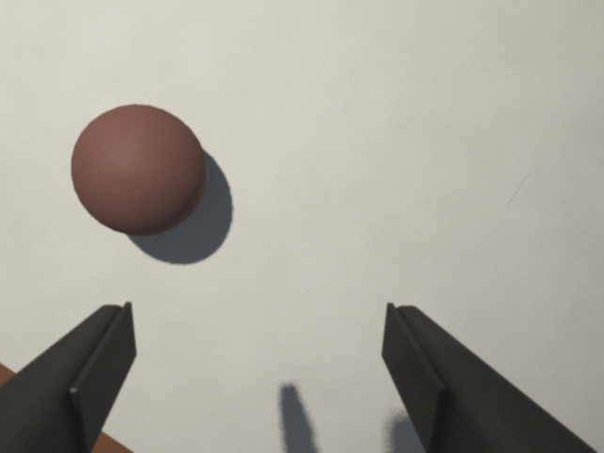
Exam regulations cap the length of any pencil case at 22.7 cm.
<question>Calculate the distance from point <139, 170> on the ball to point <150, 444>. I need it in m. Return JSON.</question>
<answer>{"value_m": 0.194}</answer>
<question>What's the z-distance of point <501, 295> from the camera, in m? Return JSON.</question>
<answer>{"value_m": 0.281}</answer>
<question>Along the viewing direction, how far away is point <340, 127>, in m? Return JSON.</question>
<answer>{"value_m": 0.25}</answer>
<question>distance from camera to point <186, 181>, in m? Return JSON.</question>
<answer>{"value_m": 0.189}</answer>
